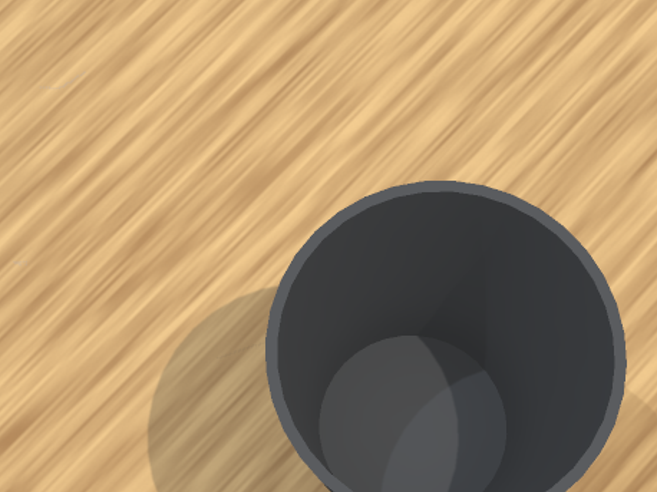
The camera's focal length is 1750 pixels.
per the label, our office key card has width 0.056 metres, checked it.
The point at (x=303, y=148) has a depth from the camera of 0.565 metres.
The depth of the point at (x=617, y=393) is 0.438 metres.
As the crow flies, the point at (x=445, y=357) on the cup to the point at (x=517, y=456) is 0.043 metres.
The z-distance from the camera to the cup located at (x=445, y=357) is 0.543 metres.
